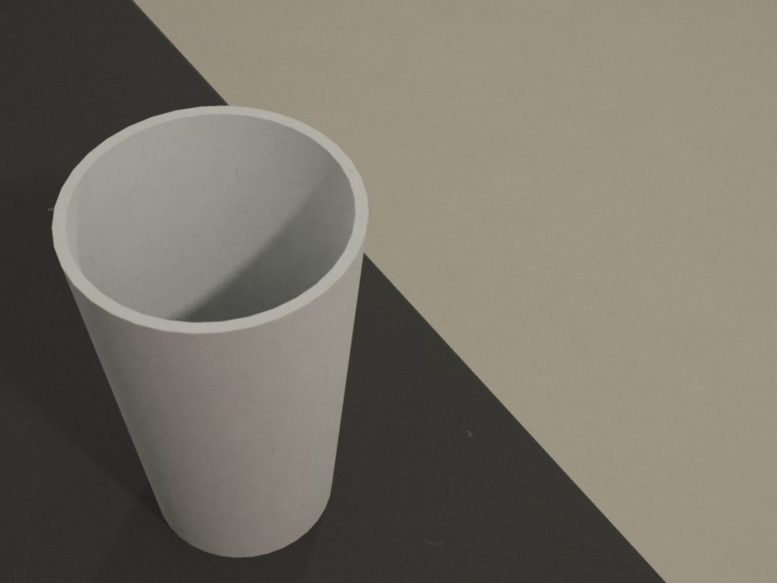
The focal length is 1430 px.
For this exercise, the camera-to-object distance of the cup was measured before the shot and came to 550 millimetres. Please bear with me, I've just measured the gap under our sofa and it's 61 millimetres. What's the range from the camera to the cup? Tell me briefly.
550 millimetres from the camera.
